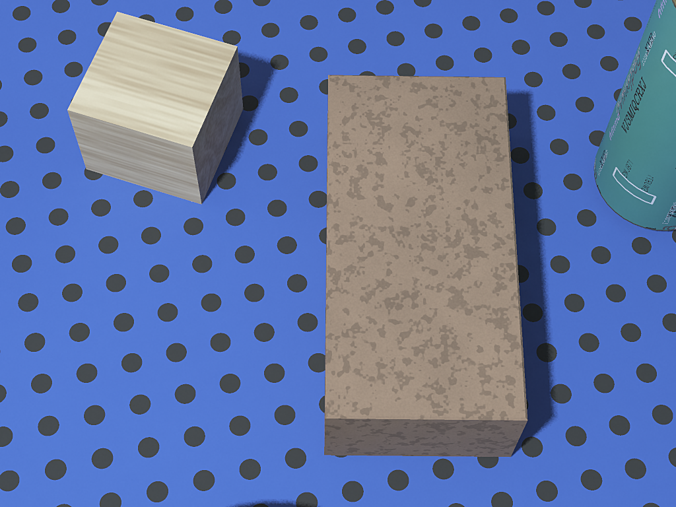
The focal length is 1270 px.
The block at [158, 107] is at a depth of 19.5 inches.
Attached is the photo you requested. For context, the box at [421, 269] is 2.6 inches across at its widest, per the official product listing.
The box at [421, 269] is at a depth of 17.3 inches.
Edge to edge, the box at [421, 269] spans 2.6 inches.
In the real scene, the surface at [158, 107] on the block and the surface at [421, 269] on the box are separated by 4.5 inches, point to point.
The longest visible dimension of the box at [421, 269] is 5.5 inches.
